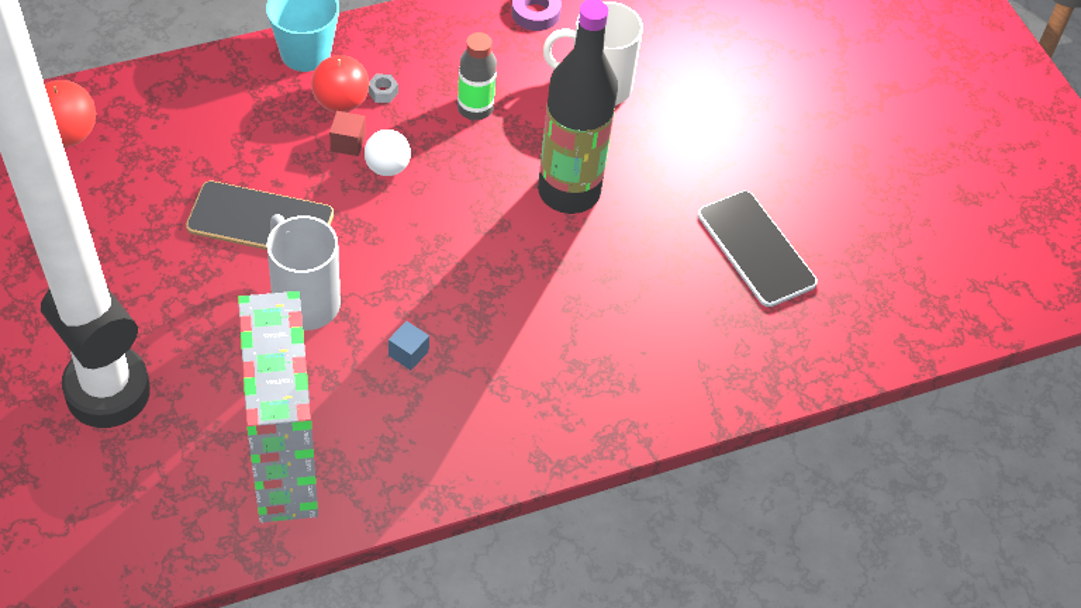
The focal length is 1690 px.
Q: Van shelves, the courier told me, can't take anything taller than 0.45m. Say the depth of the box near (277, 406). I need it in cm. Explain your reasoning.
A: Actual size ≈ 5.8 cm
Edges: (246, 409), (308, 404)
Size in pixels = √((308 − 246)² + (409 − 404)²) = 62 px
Depth = focal length × actual size ÷ size in pixels = 1690 × 5.8 ÷ 62 = 158.1 cm
